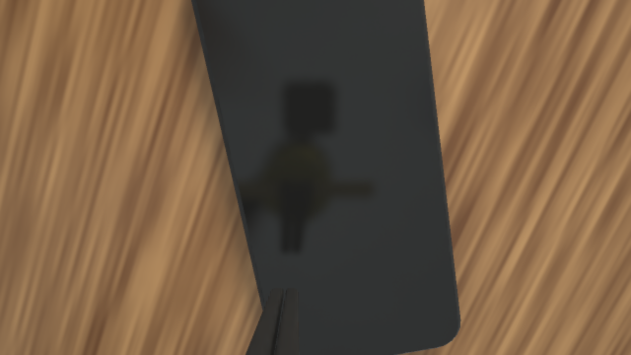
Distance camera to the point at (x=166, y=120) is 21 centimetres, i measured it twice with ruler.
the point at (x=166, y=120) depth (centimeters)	21
